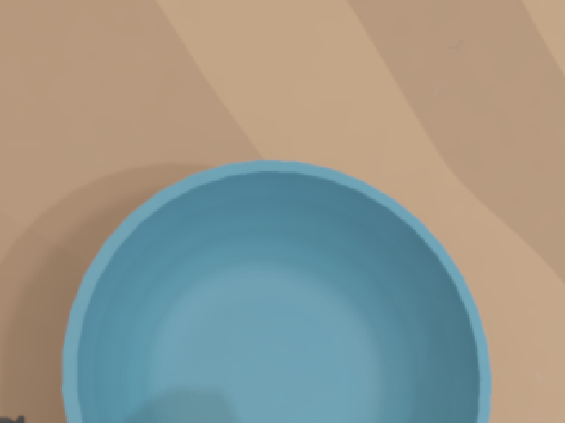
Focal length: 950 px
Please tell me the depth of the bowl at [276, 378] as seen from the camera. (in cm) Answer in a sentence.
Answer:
The depth of the bowl at [276, 378] is 23.9 centimeters.
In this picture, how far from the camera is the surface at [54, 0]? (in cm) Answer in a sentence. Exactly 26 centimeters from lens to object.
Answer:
The distance from the camera to the surface at [54, 0] is 26 centimeters.
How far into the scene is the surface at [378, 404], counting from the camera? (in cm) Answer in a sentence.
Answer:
The surface at [378, 404] is at a depth of 24.1 centimeters.
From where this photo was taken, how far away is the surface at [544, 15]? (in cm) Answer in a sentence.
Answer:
Relative to the camera, the surface at [544, 15] sits at a depth of 29.9 centimeters.
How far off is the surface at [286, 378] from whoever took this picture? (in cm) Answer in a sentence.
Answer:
In camera coordinates, the surface at [286, 378] has a depth of 23.9 centimeters.
